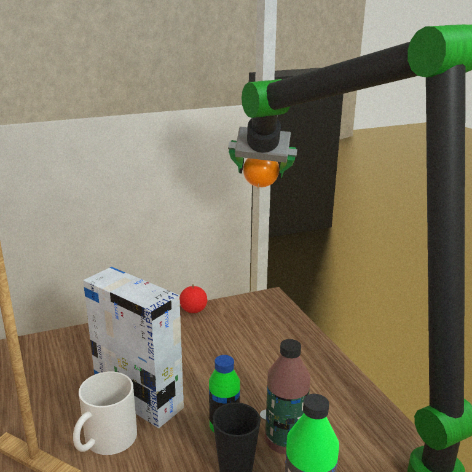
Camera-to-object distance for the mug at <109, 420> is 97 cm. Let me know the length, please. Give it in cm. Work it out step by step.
Distance ≈ 97.0 cm (as stated)
Endpoints: (105, 372), (105, 454)
Apparent span = 454 − 372 = 82 px
Focal length ≈ 530 px
Physical span = distance × apparent span / focal length = 97.0 × 82 / 530 = 15.0 cm
